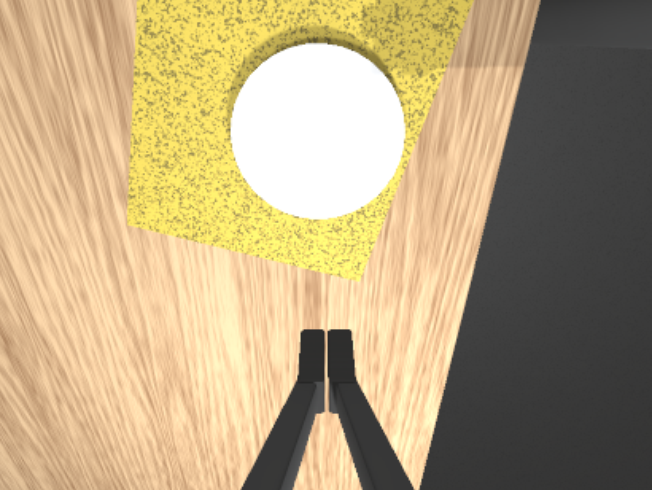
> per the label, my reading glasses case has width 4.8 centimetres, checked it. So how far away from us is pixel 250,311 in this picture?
49.3 centimetres
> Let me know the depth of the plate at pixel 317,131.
37.5 centimetres
